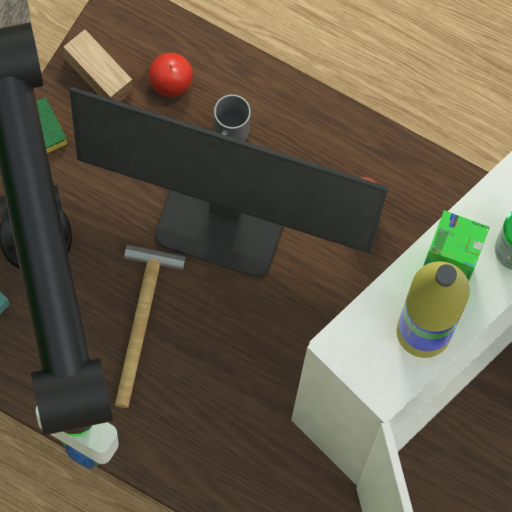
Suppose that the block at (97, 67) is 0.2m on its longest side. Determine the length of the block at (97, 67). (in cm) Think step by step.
Real size ~ 20.0 cm (your figure)
Answer: 20.0 cm
